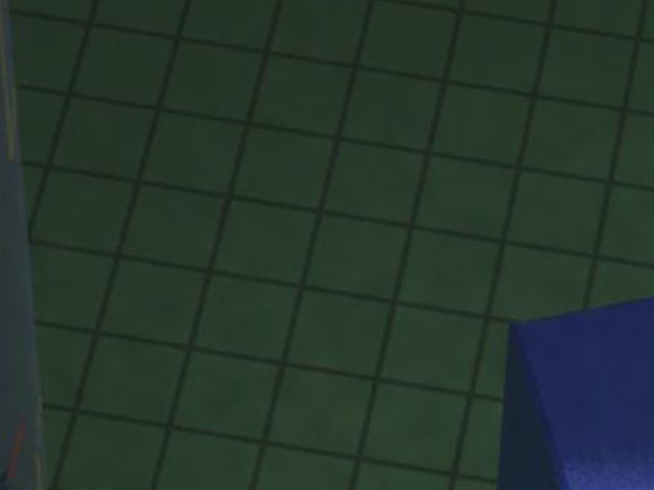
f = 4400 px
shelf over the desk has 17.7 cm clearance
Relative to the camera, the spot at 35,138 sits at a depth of 40.9 cm.
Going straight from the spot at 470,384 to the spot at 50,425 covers 3.8 cm.
